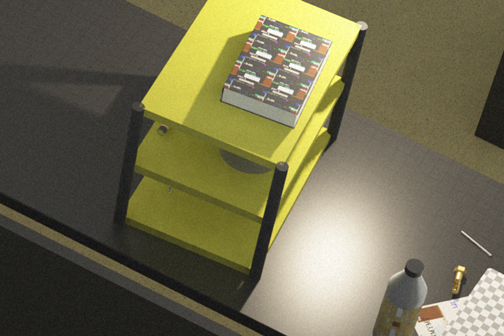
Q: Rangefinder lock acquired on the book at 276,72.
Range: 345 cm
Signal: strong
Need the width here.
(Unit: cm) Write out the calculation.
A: Distance ≈ 345.0 cm, as given
Endpoints: (240, 54), (313, 88)
Span in pixels = √((313 − 240)² + (88 − 54)²) = 81 px
Focal length ≈ 2120 px
True span = distance × span in pixels / focal length = 345.0 × 81 / 2120 = 13.2 cm
